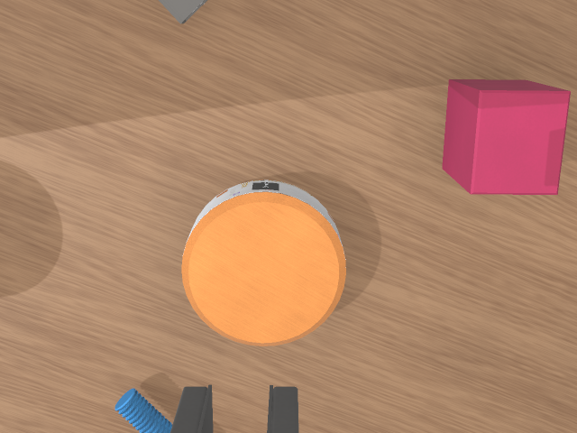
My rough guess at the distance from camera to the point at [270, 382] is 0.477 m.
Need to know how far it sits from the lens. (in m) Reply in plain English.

The point at [270, 382] sits 0.402 m from the camera.

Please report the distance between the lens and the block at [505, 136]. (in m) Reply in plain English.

The camera sees the block at [505, 136] at a depth of 0.304 m.

